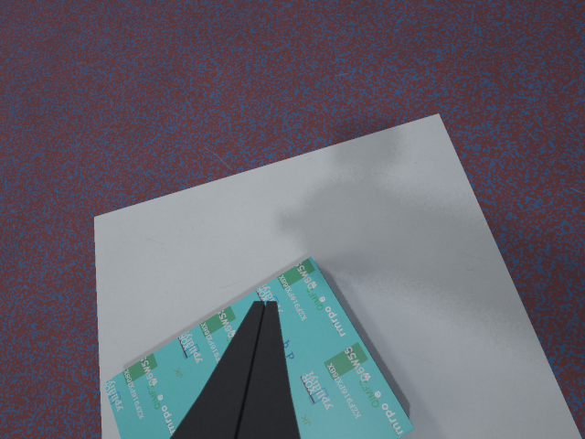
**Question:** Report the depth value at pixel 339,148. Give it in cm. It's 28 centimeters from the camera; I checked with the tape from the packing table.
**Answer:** 28

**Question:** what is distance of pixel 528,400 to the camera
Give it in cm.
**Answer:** 20.7

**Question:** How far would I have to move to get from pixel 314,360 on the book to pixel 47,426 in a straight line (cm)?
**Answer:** 24.1

